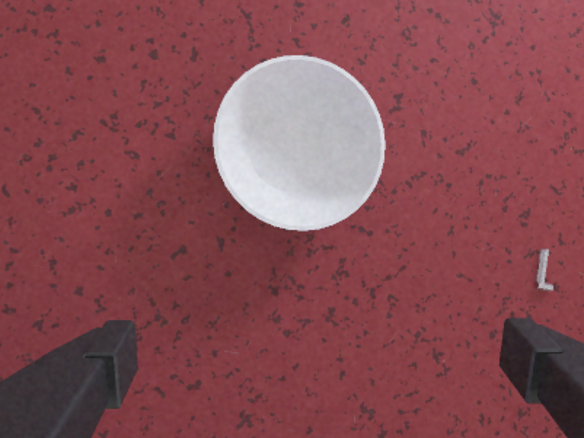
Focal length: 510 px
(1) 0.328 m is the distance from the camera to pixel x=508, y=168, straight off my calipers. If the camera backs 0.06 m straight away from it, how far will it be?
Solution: That comes to 0.388 m.
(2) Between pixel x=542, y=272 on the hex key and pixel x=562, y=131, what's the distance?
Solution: 0.096 m
